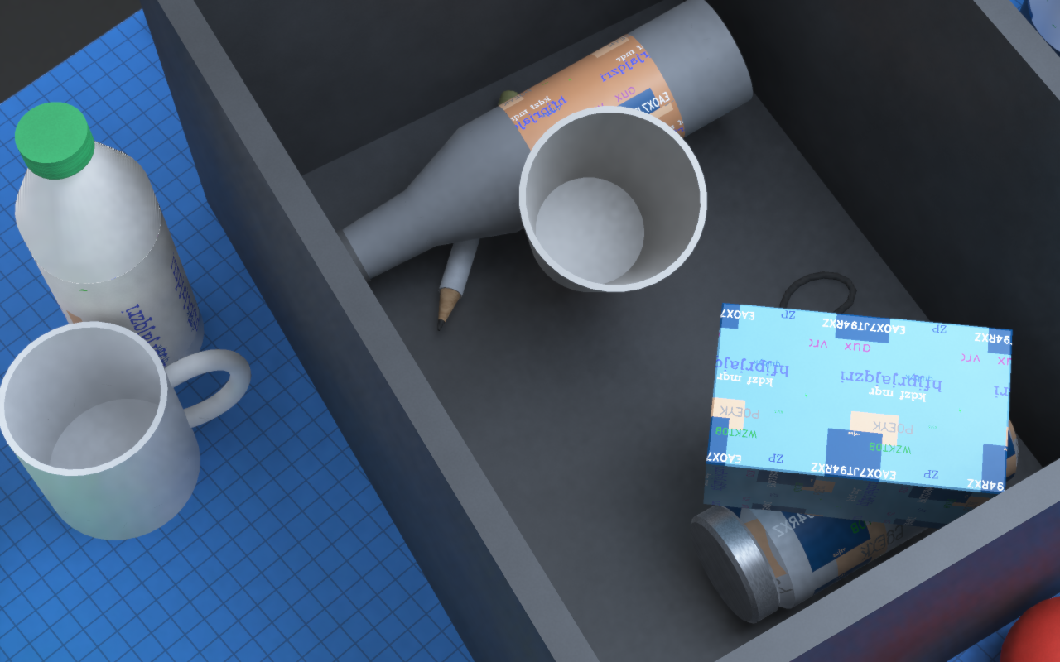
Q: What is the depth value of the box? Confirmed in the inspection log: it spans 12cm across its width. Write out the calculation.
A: Actual size = 12.0 cm, as given
Edges: (712, 404), (1007, 432)
Size in pixels = √((1007 - 712)² + (432 - 404)²) = 296 px
Focal length ≈ 1740 px
Depth = focal length · actual size / size in pixels = 1740 · 12.0 / 296 = 70.5 cm
